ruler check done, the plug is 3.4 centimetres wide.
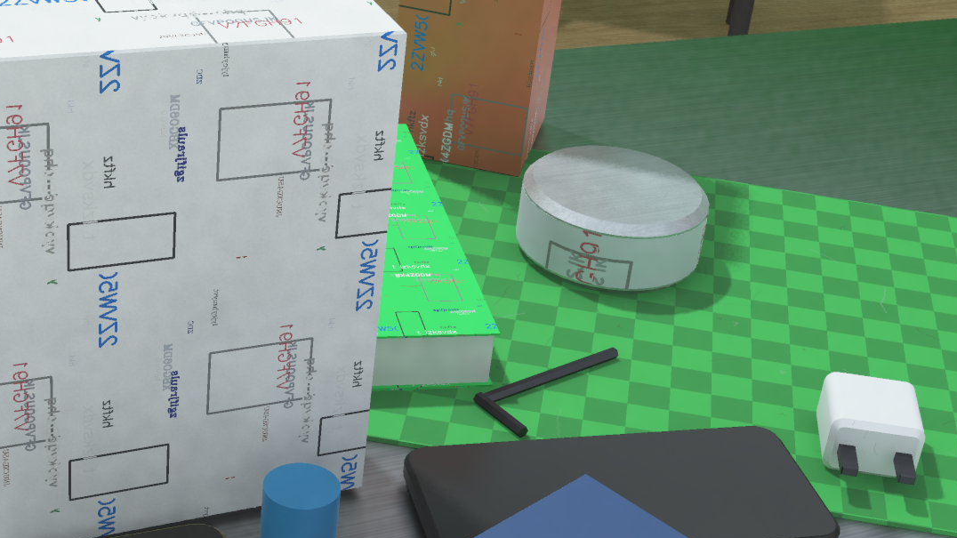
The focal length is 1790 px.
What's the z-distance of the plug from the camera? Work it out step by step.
Real size: about 3.4 cm (from the question)
Opposite edges: (818, 420), (924, 435)
Apparent size = sqrt((924 - 818)^2 + (435 - 420)^2) = 107 px
Depth = focal length * real size / apparent size = 1790 * 3.4 / 107 = 56.9 cm
